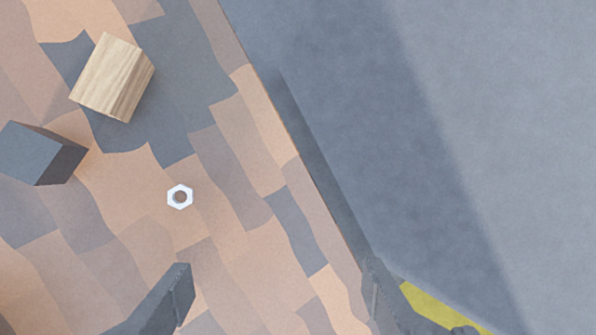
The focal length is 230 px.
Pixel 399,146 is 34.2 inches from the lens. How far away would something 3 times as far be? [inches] 102.6 inches
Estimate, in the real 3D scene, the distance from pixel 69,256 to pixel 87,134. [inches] ~4.6 inches
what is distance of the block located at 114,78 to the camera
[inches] ~7.9 inches
